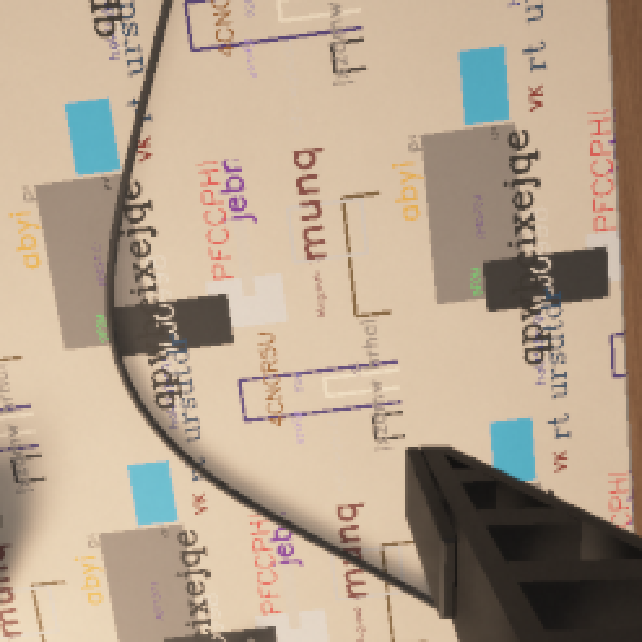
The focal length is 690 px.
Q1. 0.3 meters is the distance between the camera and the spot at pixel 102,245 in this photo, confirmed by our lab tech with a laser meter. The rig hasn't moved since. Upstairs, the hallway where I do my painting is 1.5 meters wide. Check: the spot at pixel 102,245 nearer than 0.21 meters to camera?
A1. No

